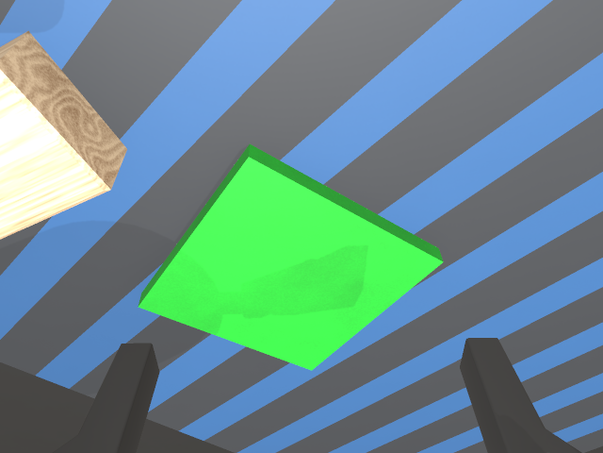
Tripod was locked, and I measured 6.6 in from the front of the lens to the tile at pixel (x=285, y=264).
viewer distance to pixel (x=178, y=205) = 6.2 in
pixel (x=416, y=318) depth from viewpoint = 7.9 in
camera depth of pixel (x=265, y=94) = 5.3 in
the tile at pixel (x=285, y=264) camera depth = 6.6 in
